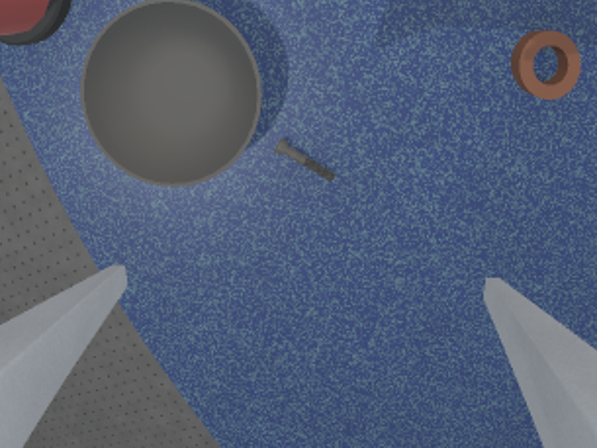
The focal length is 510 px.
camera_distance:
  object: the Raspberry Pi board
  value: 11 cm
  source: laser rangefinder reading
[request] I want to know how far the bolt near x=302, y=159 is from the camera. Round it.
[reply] 40 cm
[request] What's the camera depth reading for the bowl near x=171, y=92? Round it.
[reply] 39 cm
